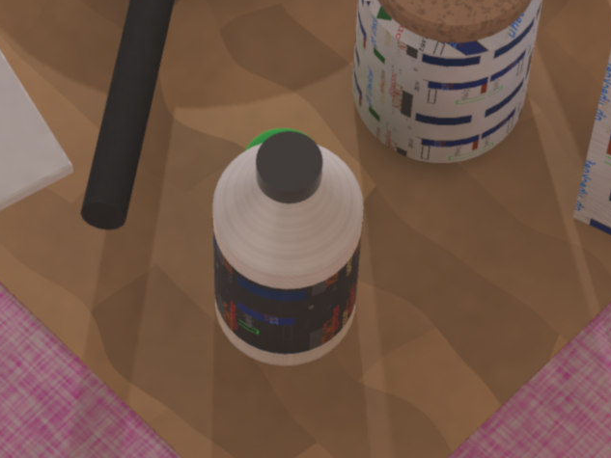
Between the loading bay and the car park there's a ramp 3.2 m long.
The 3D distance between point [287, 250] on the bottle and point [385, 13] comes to 0.13 m.
